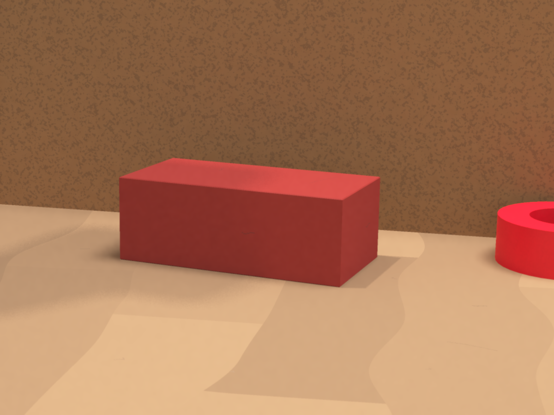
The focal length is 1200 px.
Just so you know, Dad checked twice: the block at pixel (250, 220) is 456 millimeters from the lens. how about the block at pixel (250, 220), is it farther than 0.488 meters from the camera No.
